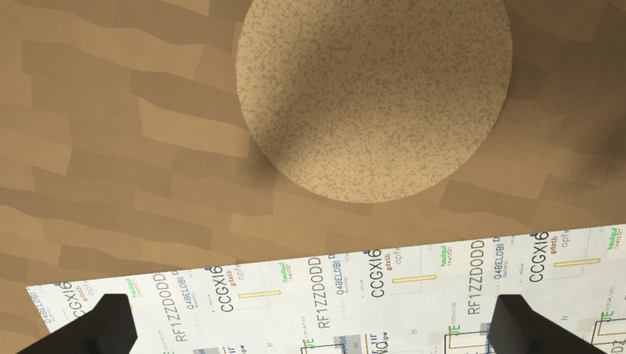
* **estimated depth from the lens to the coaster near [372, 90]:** 11.6 centimeters
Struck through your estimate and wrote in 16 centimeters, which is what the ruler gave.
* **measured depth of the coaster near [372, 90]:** 16 centimeters
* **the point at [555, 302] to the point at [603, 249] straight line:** 4 centimeters
